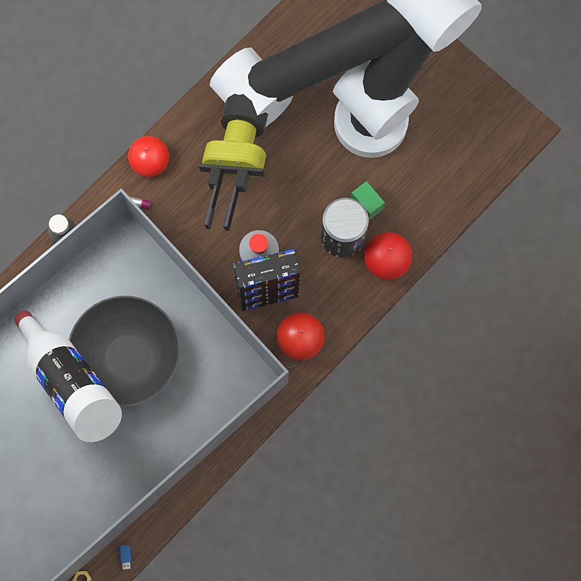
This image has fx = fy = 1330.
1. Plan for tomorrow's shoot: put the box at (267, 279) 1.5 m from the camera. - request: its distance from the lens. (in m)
2.05
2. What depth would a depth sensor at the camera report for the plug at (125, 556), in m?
2.11
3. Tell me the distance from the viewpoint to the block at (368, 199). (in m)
2.21
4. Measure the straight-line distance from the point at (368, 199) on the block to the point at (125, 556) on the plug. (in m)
0.7
